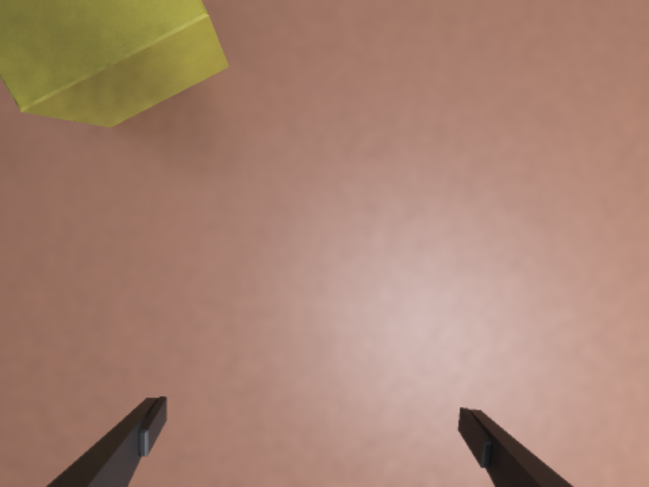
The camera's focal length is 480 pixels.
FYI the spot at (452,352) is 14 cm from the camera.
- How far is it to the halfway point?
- 7 cm
